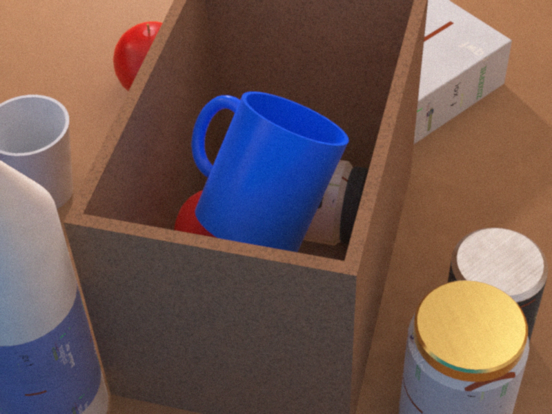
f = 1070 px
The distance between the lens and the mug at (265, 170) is 0.75 metres.
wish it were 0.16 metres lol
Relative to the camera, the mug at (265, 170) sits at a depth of 0.75 metres.
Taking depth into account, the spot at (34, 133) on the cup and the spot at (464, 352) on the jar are 0.484 metres apart.
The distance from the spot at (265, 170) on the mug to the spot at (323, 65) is 0.226 metres.
